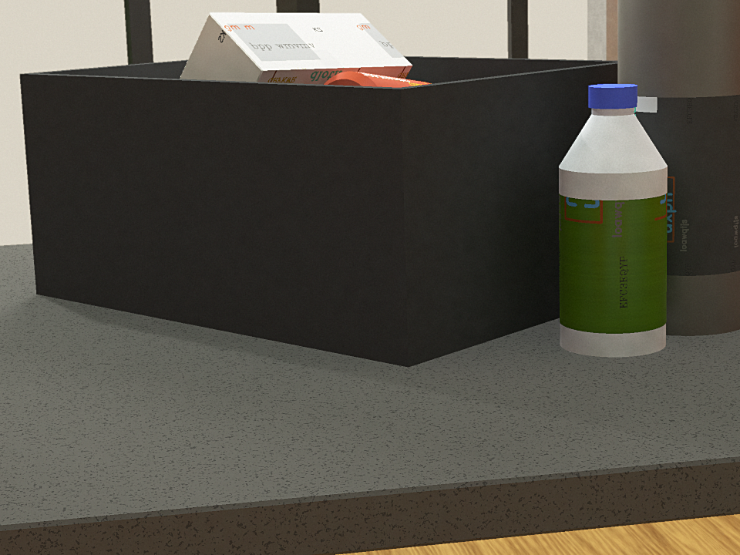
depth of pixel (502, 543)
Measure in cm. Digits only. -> 262.2
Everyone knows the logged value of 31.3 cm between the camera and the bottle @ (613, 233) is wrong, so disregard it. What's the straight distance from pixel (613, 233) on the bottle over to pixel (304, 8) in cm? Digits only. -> 315.9
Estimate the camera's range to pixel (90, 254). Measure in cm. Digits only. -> 112.7
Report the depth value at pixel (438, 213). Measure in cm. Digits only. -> 93.6
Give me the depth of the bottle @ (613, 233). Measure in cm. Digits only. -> 92.3
